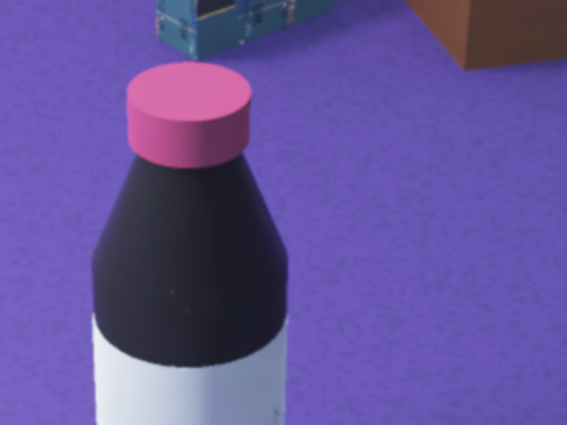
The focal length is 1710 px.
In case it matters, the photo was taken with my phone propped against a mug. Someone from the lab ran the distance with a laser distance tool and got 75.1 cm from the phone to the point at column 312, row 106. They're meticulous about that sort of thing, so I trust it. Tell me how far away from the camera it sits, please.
75.1 cm
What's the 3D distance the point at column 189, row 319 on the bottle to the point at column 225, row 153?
4.3 cm
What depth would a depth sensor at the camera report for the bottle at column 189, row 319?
42.5 cm
